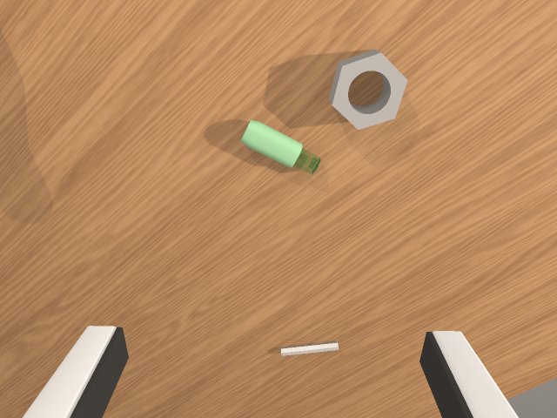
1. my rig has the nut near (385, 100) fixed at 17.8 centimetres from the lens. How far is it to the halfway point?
That would be 8.9 centimetres.
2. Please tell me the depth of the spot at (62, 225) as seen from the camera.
22.5 centimetres.
